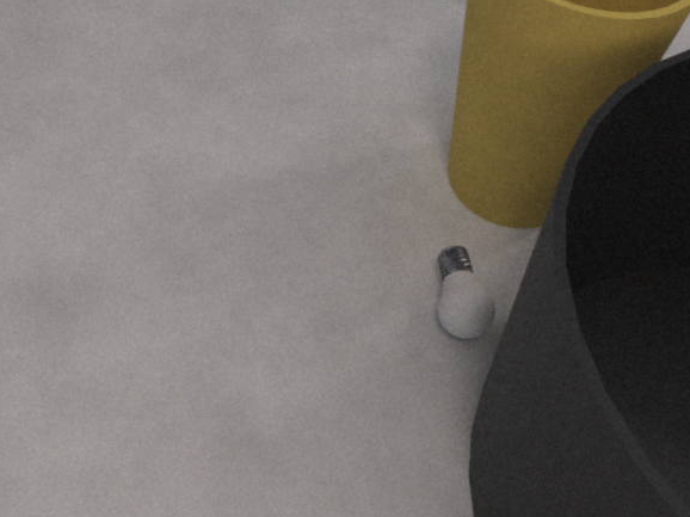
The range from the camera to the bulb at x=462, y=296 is 332 mm.
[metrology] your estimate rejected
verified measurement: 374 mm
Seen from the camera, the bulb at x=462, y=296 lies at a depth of 374 mm.
